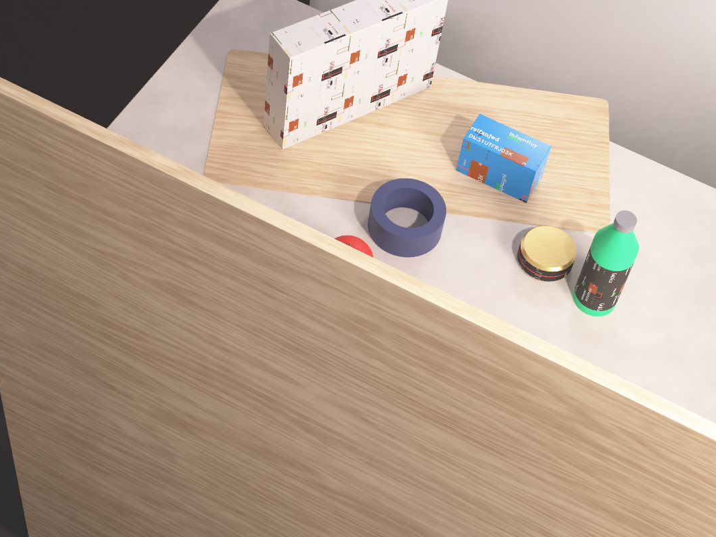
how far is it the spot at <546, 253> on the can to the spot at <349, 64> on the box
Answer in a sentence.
As the crow flies, the spot at <546, 253> on the can to the spot at <349, 64> on the box is 0.41 meters.
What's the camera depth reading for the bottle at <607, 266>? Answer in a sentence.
Relative to the camera, the bottle at <607, 266> sits at a depth of 2.05 meters.
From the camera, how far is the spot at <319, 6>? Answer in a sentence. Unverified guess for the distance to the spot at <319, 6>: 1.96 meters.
The z-distance from the camera to the spot at <319, 6> is 2.93 meters.
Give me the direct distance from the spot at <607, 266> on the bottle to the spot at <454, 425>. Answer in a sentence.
From the spot at <607, 266> on the bottle to the spot at <454, 425> it is 0.41 meters.
